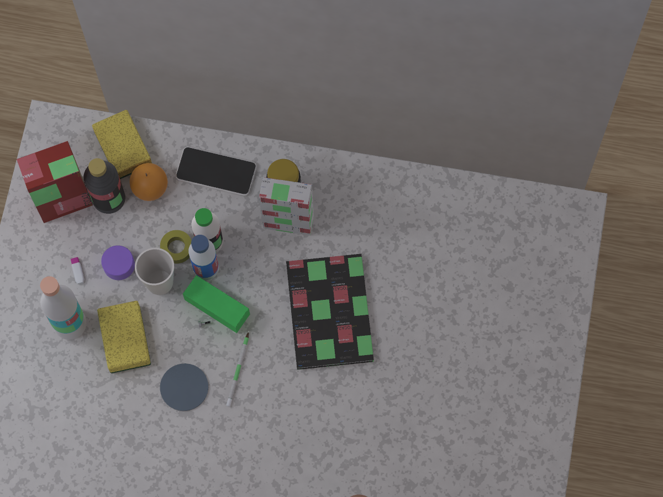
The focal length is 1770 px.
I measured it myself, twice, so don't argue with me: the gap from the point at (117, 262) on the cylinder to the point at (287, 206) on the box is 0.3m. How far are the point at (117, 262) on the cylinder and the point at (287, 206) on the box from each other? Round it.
0.3m
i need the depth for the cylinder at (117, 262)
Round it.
approximately 2.9m
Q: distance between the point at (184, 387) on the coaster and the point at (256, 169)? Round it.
approximately 0.4m
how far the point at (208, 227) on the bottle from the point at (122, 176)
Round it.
approximately 0.2m
